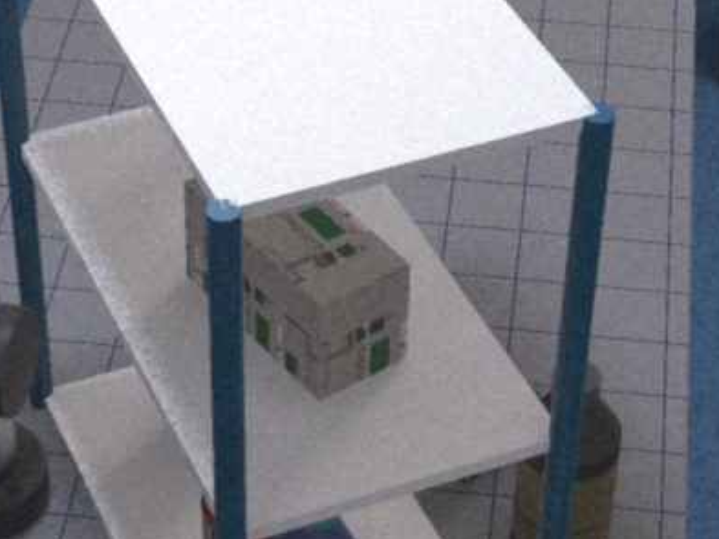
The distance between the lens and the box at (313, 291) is 1.3 m.
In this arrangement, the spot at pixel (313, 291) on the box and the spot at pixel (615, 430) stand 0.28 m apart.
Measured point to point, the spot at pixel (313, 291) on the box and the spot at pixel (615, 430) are 0.28 m apart.
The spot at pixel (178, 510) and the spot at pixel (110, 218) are 0.22 m apart.
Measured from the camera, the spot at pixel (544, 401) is 1.47 m away.
